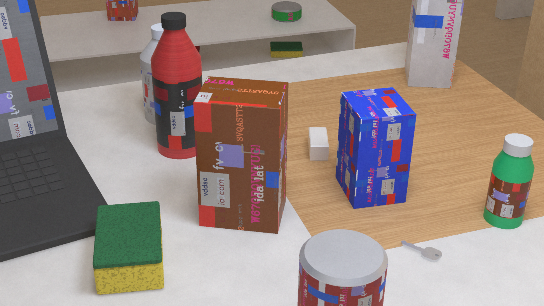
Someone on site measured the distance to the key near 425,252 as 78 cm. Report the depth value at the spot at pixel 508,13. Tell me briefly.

The spot at pixel 508,13 is at a depth of 393.2 cm.

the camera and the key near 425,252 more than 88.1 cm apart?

No

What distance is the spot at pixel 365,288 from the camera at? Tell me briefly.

In camera coordinates, the spot at pixel 365,288 has a depth of 58.4 cm.

